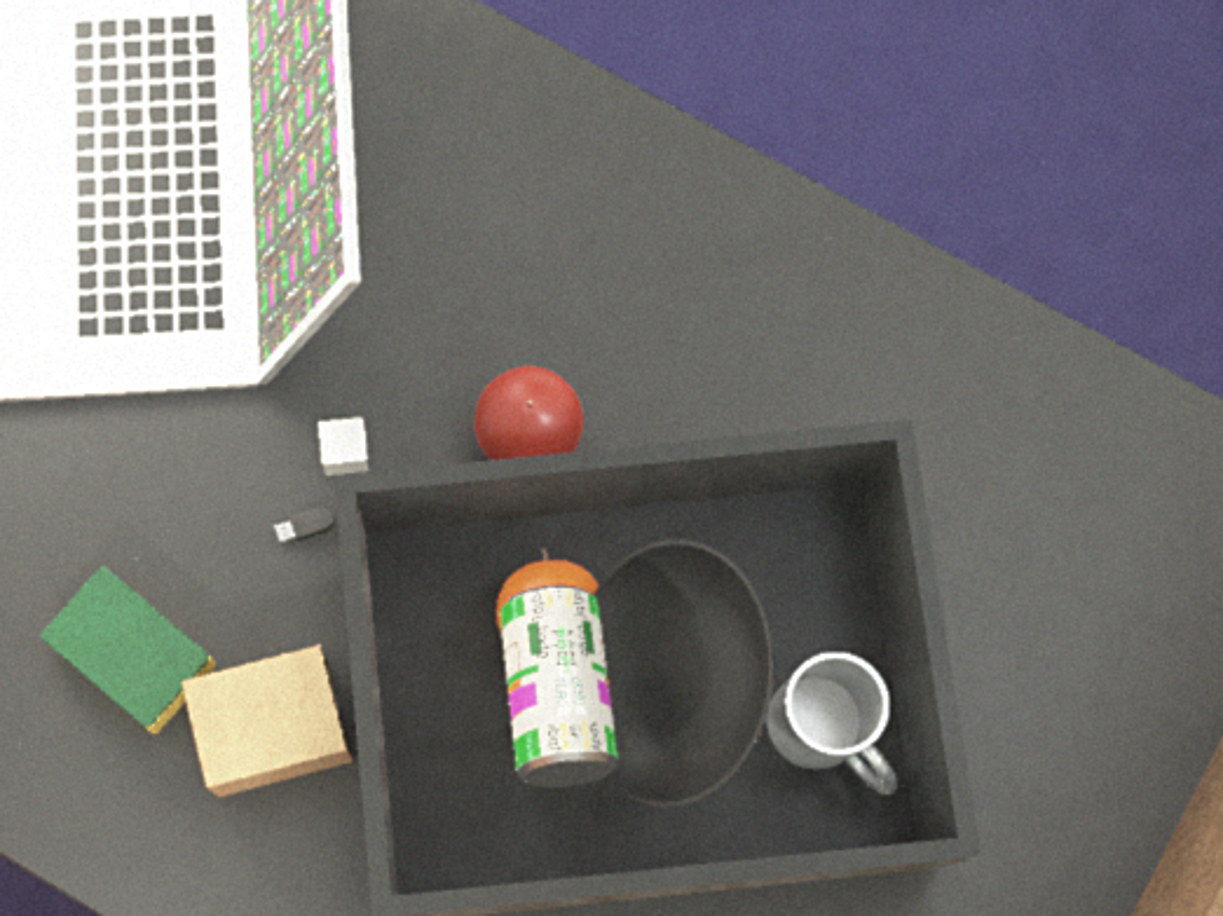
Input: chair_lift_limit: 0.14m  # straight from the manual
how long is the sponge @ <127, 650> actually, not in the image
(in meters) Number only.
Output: 0.11
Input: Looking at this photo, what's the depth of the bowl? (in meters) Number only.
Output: 1.29
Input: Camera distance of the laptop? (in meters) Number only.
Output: 1.46
